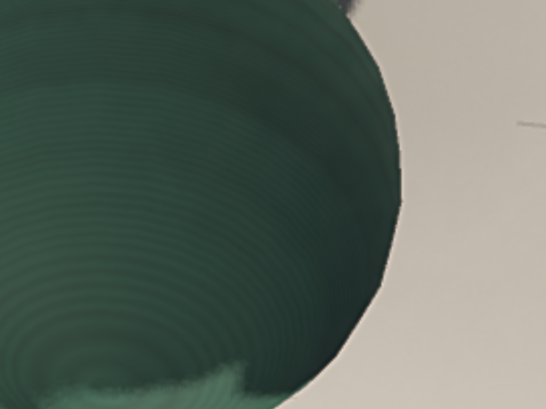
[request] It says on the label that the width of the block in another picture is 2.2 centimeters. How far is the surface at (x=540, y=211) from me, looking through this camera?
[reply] 14.6 centimeters.
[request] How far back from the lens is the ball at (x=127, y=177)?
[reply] 8.5 centimeters.
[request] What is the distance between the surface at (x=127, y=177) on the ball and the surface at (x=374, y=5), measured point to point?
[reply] 5 centimeters.
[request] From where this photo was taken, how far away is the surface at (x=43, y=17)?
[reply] 8.9 centimeters.
